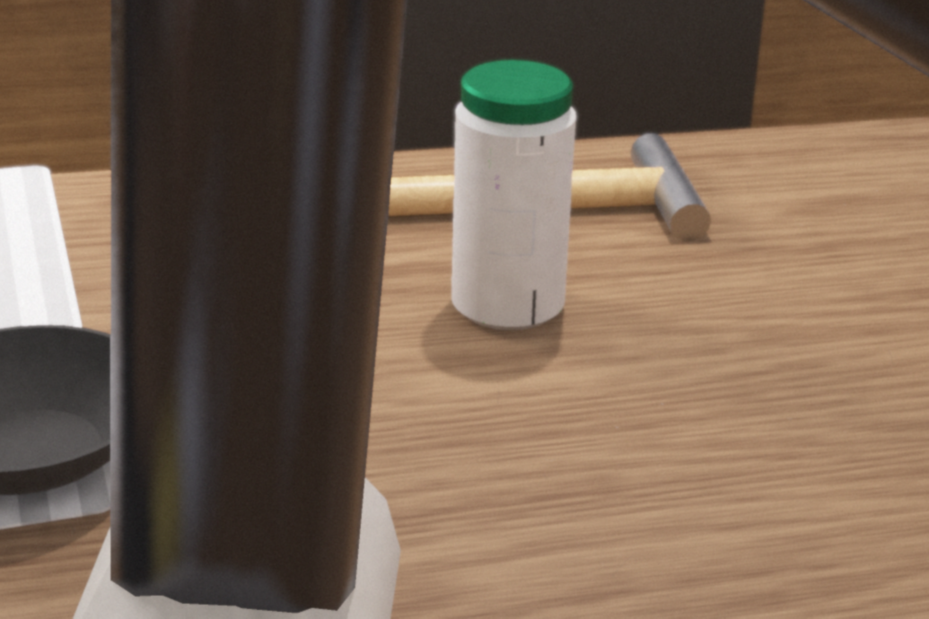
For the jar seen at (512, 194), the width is 64 mm.
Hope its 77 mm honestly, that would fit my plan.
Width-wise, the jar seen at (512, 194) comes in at 64 mm.
